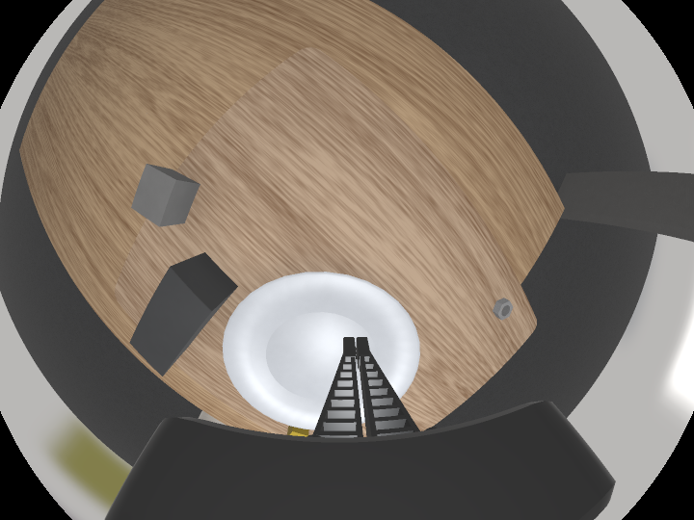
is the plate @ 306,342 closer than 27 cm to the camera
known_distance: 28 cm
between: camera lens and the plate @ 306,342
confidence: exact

No

